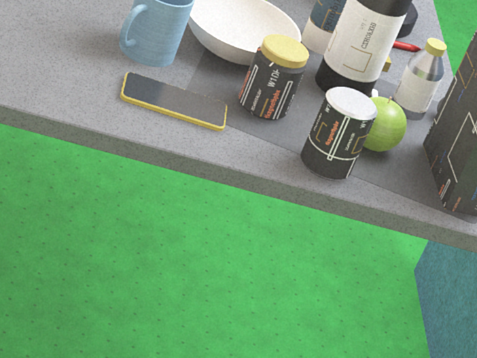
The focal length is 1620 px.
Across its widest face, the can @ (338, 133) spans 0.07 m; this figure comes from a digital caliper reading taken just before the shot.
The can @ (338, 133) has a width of 0.07 m.
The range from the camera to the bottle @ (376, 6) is 2.29 m.
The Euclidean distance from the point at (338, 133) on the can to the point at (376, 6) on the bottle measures 0.25 m.
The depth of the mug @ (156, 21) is 2.23 m.
